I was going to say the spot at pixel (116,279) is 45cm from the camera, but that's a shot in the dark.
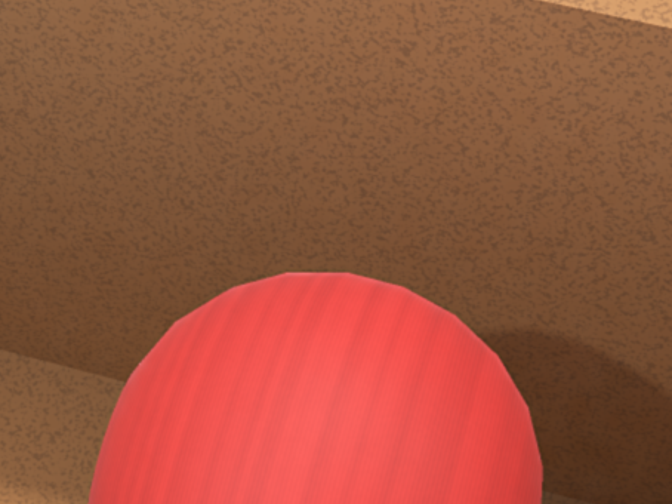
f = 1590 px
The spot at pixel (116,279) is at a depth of 38cm.
